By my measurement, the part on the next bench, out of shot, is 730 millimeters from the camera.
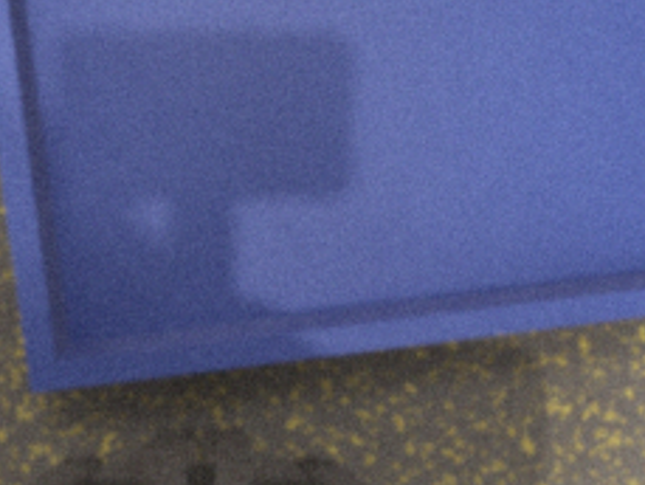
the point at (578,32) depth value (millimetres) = 162
